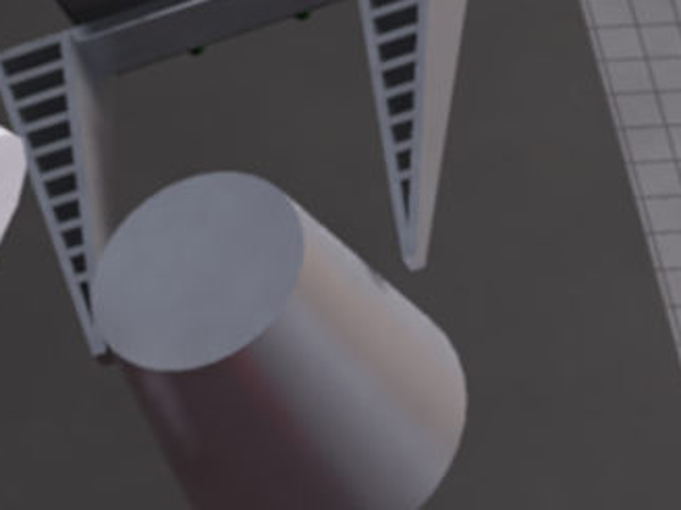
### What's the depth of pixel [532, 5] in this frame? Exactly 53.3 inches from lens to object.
53.3 inches from the camera.

